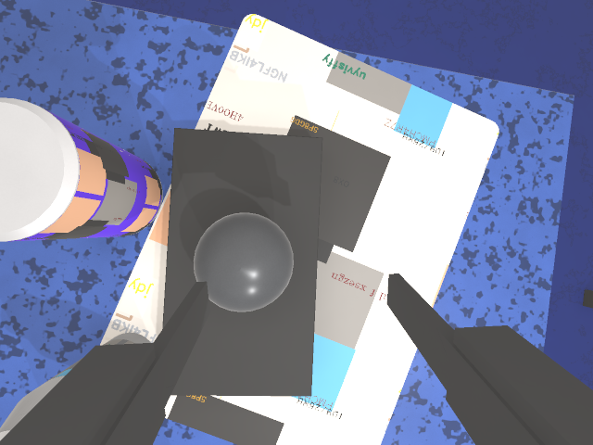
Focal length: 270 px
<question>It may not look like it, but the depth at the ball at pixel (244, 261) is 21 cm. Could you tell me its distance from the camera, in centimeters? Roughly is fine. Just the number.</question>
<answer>21</answer>
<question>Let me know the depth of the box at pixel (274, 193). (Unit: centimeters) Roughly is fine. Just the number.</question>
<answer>30</answer>
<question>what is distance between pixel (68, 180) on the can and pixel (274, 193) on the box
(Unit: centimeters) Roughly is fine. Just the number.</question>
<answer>18</answer>
